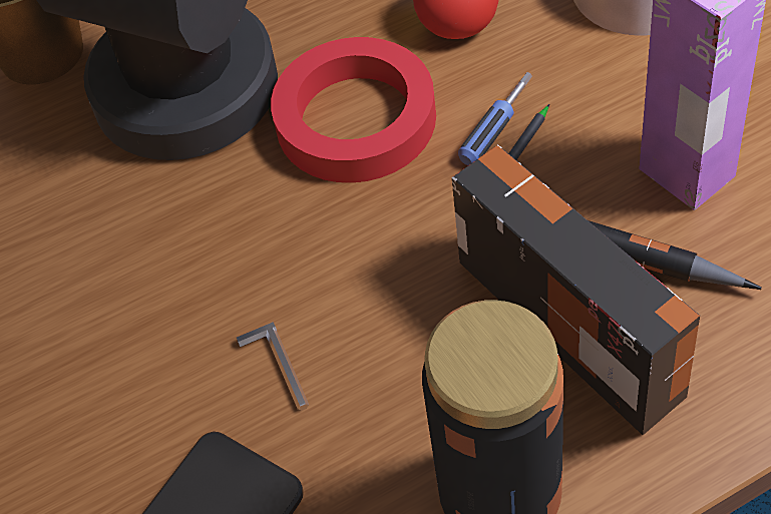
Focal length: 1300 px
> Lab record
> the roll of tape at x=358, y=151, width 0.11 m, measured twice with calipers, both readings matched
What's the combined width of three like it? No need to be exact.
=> 0.33 m
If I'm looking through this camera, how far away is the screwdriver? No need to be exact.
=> around 0.87 m
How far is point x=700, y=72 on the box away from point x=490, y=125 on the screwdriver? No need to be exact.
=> around 0.17 m
